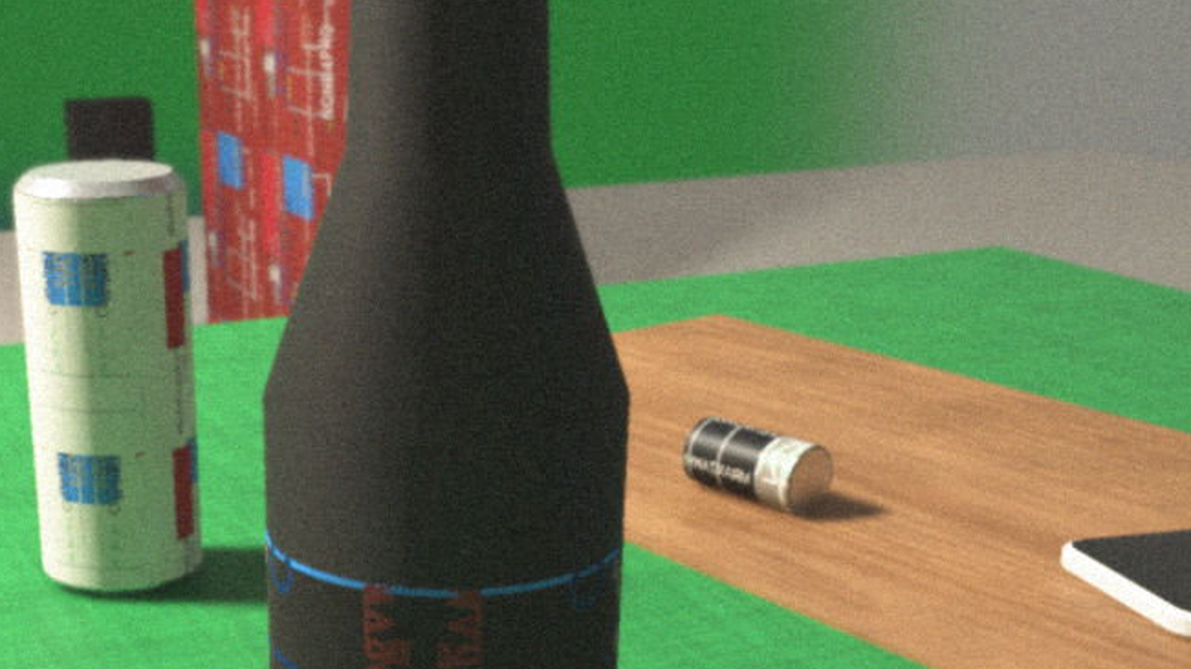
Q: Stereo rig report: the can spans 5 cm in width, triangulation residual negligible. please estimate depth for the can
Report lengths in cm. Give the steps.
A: True size = 5.0 cm, as given
Edges: (29, 382), (194, 375)
Size in the image = sqrt((194 - 29)**2 + (382 - 375)**2) = 165 px
Focal length ~ 1750 px
Distance = focal length * true size / size in the image = 1750 * 5.0 / 165 = 53.0 cm
